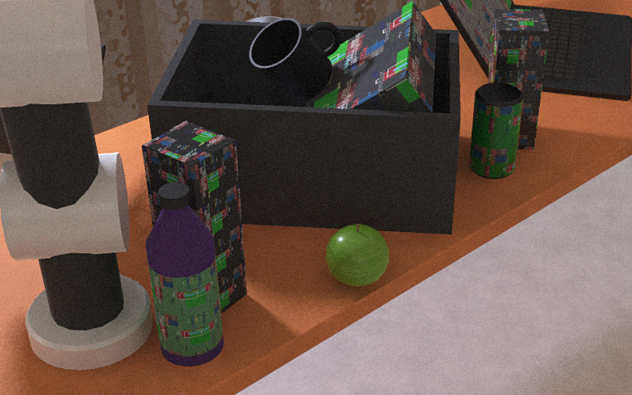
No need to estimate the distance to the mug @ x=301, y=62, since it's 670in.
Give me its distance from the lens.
Roughly 49.2in. The 670in figure must have the wrong number or unit.
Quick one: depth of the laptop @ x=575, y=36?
approx. 68in
